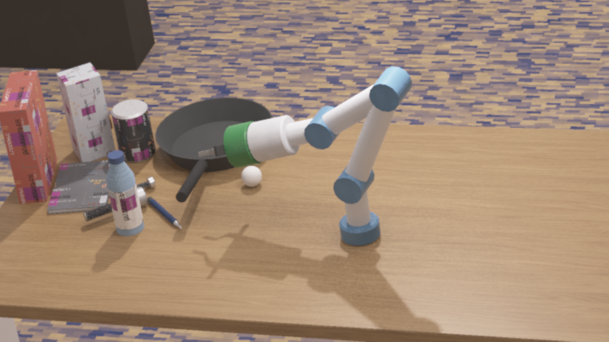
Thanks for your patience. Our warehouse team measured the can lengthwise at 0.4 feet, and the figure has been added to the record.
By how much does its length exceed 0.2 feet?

0.2 feet.

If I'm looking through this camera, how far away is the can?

12.1 feet.

